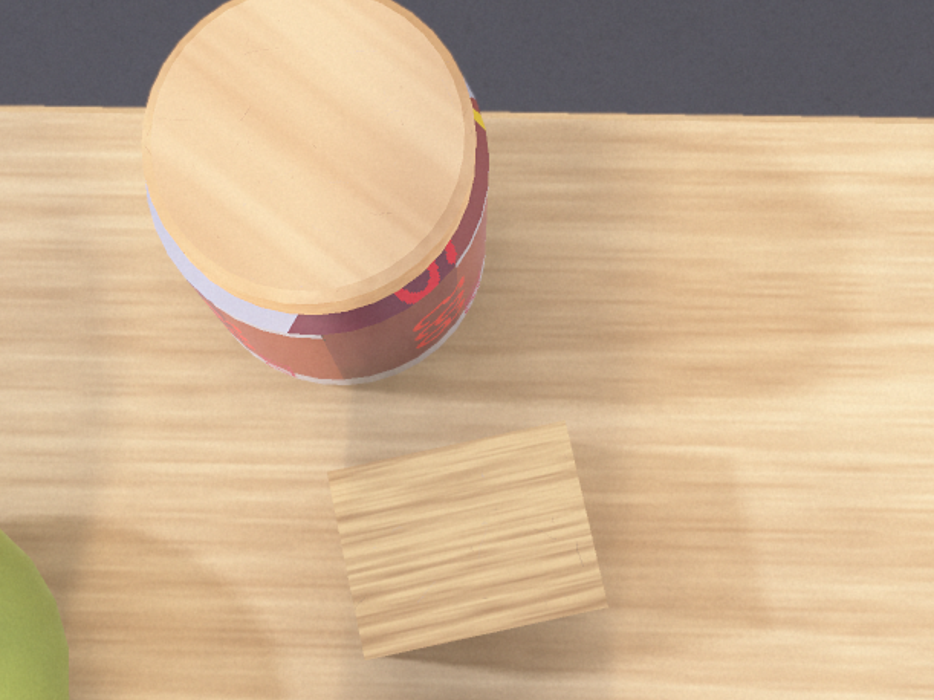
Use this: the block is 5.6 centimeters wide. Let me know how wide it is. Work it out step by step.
Actual size ≈ 5.6 cm (as stated)
No estimate is needed, so the answer is 5.6 cm.
